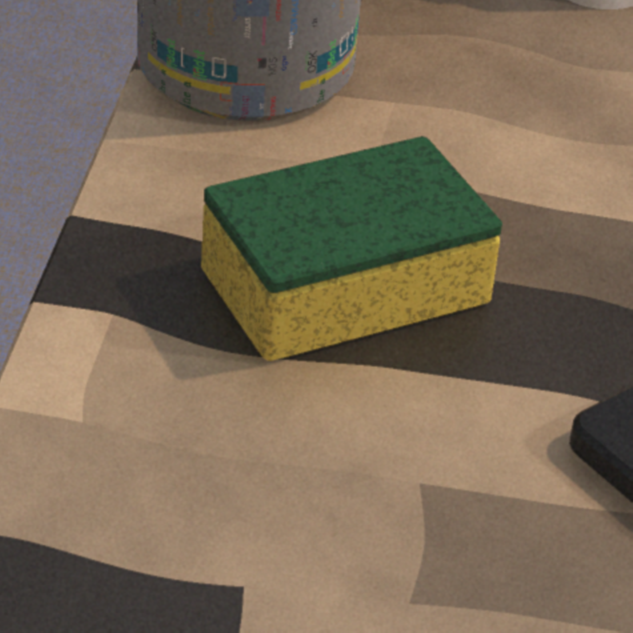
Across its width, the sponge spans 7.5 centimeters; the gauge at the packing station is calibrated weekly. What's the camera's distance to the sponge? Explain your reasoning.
Physical size = 7.5 cm (as stated)
Edge pixels: (329, 159), (375, 332)
Size in the image = √((375 - 329)² + (332 - 159)²) = 179 px
Focal length ≈ 2040 px
Distance from the camera = focal length × physical size / size in the image = 2040 × 7.5 / 179 = 85.5 cm
